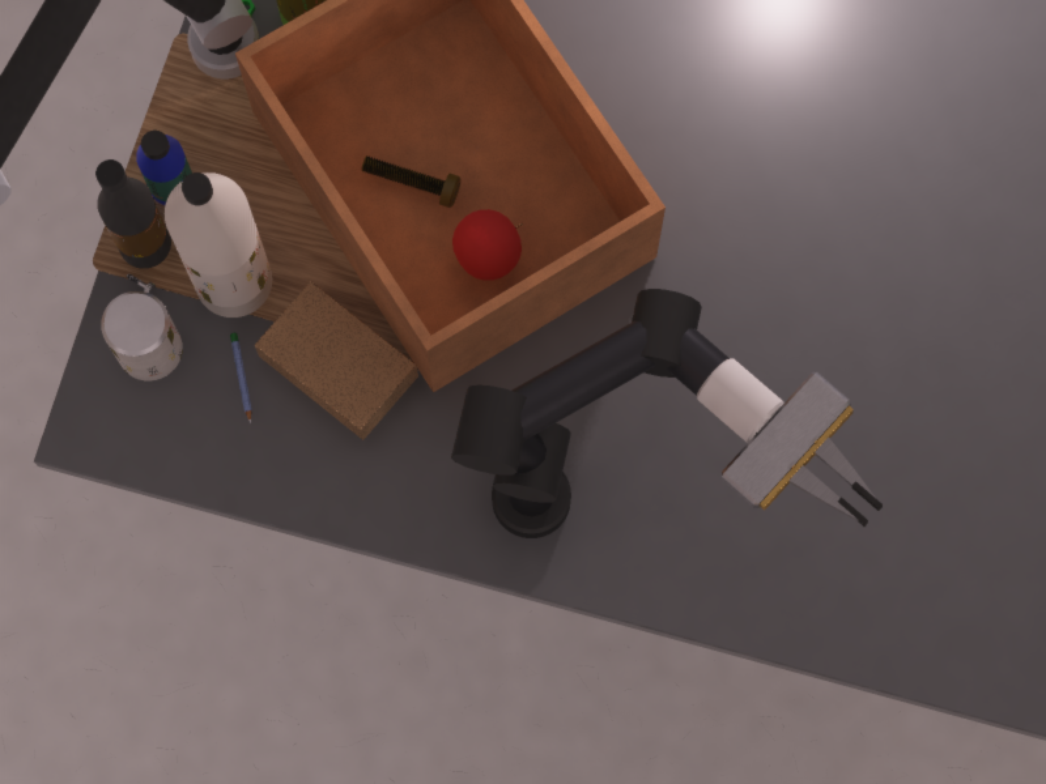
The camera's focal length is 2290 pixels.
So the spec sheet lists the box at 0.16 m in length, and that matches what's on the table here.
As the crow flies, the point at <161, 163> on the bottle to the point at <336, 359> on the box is 0.29 m.
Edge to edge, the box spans 0.1 m.
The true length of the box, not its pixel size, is 0.16 m.
